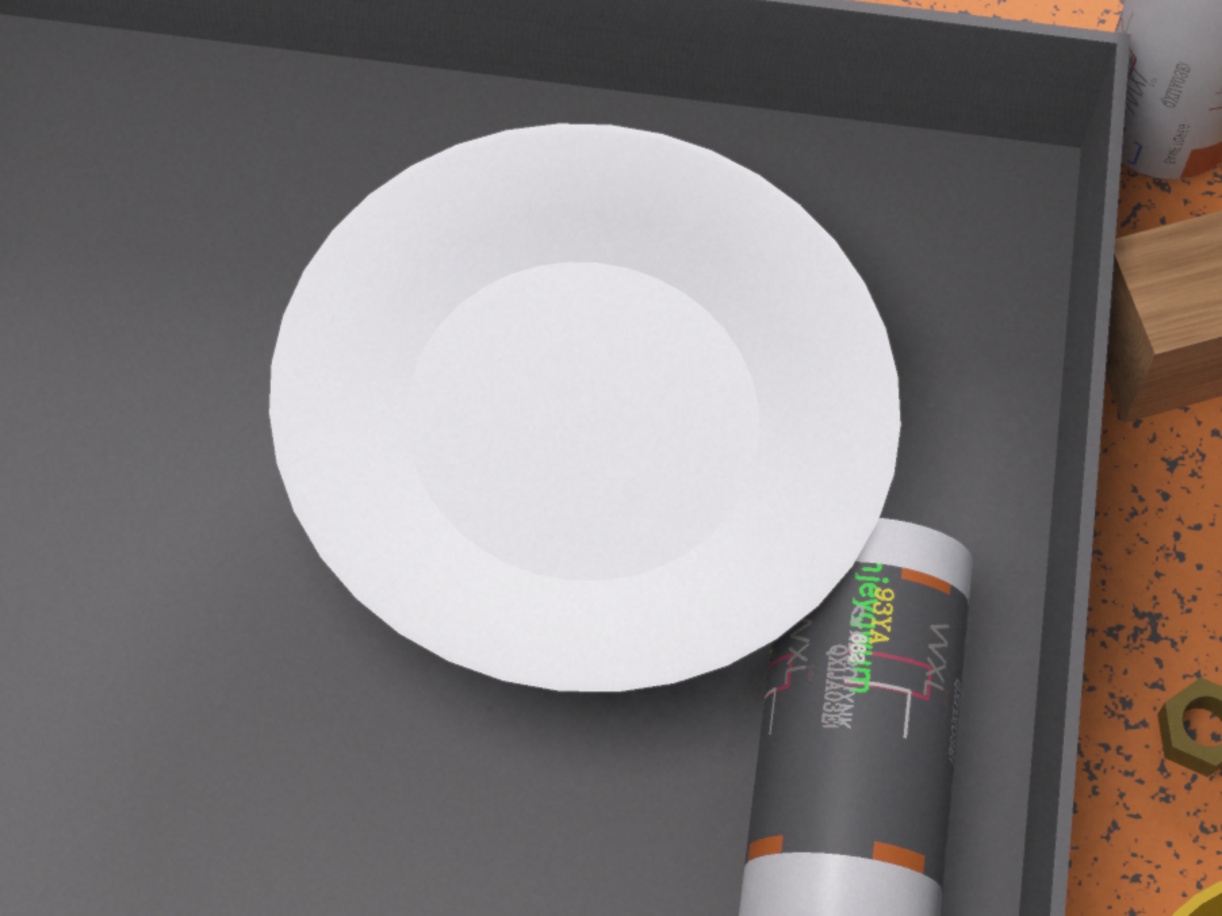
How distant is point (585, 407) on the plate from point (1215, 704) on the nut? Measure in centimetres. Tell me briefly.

roughly 22.5 centimeters

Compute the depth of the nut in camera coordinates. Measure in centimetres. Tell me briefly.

About 90.3 centimeters from the camera.

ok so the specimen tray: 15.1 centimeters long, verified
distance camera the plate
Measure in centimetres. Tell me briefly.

Close to 89.6 centimeters.

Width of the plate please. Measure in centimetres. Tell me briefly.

19.7 centimeters, roughly.

